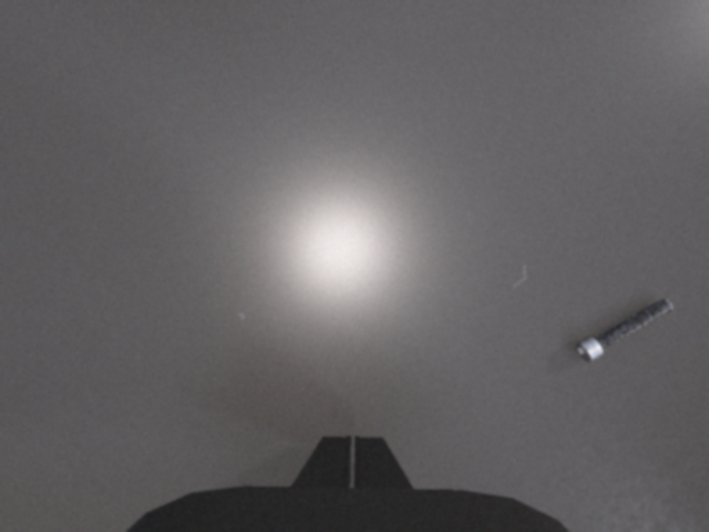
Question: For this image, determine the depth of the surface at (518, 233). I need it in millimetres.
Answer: 129 mm

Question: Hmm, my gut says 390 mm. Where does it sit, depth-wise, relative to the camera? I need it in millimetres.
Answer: 129 mm

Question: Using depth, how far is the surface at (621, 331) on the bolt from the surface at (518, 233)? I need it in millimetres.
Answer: 38 mm

